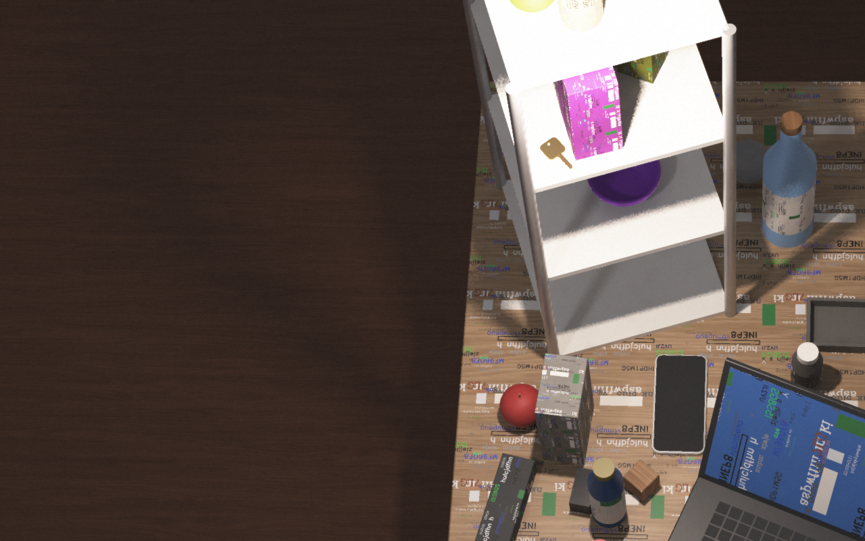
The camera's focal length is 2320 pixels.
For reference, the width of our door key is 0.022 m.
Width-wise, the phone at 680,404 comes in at 0.08 m.
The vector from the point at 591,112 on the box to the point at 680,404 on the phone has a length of 0.62 m.
